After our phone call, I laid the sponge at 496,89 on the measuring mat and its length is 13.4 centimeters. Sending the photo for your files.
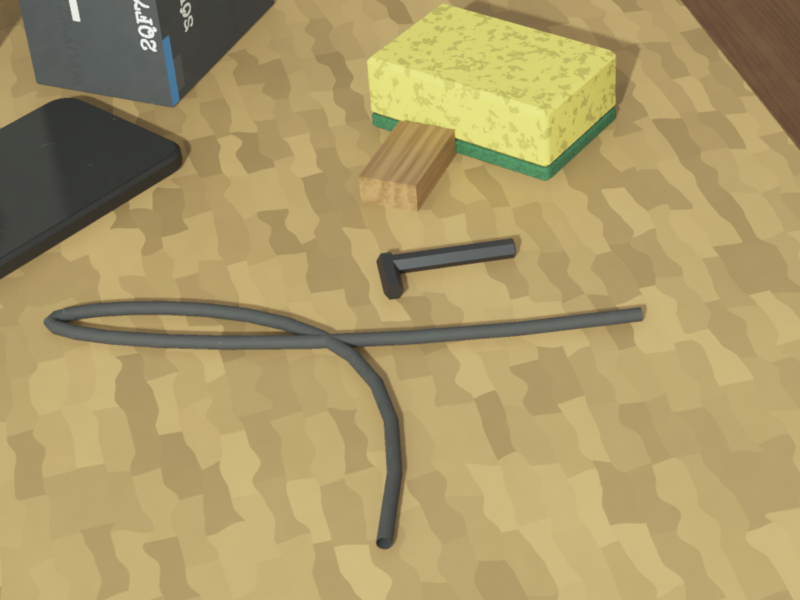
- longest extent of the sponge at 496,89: 13.4 centimeters
